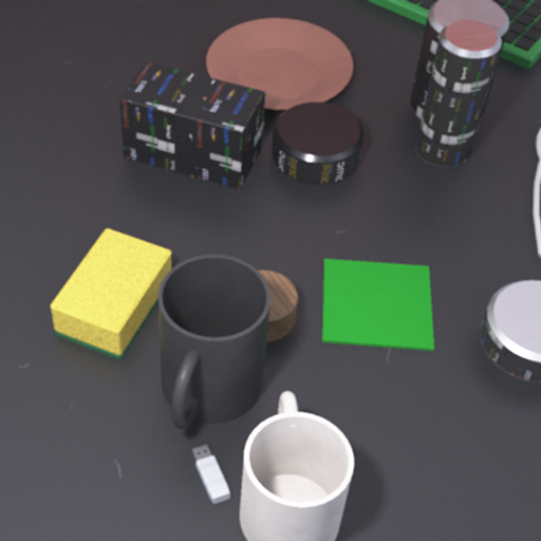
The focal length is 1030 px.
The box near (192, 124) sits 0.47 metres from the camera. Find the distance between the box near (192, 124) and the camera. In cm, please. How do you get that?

Distance = 47.0 cm, as given
Answer: 47.0 cm
